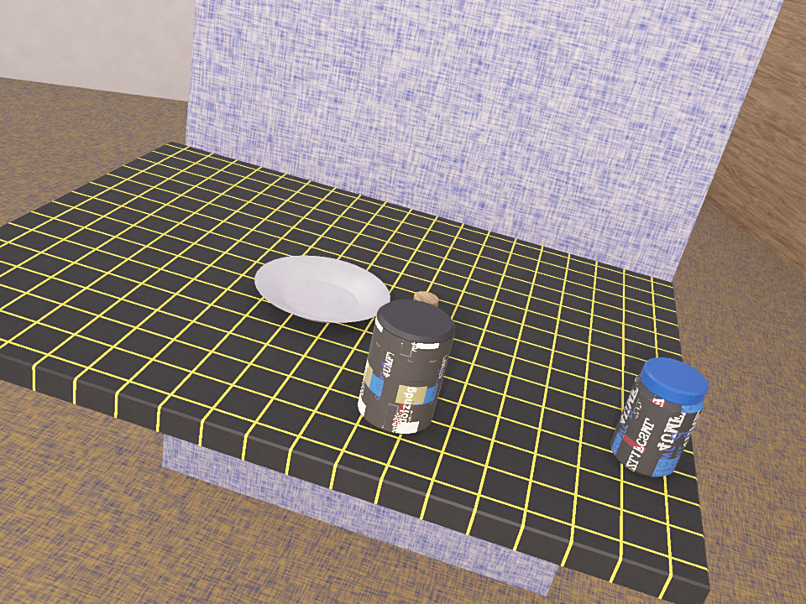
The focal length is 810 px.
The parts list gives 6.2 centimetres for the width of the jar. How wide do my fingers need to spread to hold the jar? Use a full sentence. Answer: The span of the jar from edge to edge is 6.2 centimetres.
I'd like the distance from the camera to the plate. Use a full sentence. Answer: The range from the camera to the plate is 95.4 centimetres.
